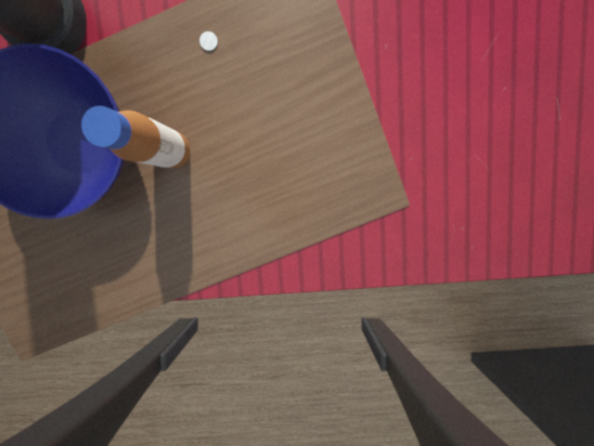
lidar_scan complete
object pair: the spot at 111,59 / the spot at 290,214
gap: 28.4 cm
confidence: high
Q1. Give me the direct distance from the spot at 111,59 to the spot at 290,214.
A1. The spot at 111,59 and the spot at 290,214 are 28.4 cm apart.

